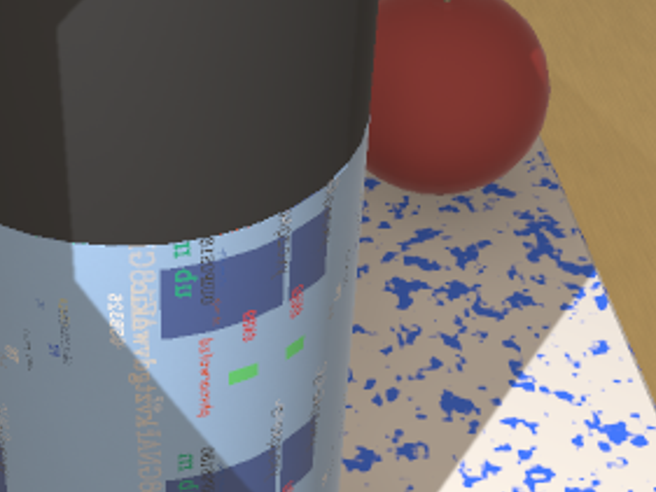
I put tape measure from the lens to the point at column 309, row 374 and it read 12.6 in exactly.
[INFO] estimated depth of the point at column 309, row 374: 12.6 in.
